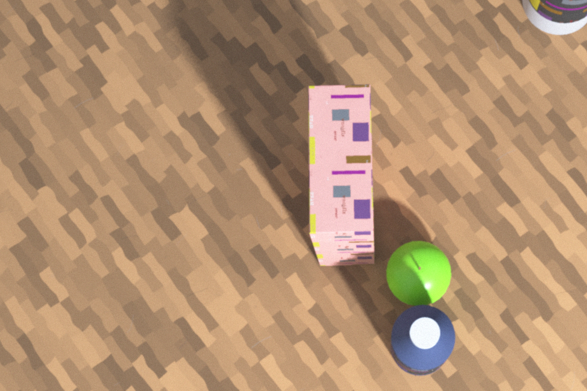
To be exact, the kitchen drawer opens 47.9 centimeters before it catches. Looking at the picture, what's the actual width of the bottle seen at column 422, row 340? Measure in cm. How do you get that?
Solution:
Distance from the camera ~ 122.7 cm
Endpoints: (391, 336), (454, 343)
Span in the image = sqrt((454 - 391)**2 + (343 - 336)**2) = 63 px
Focal length ~ 1190 px
Actual span = distance from the camera * span in the image / focal length = 122.7 * 63 / 1190 = 6.5 cm
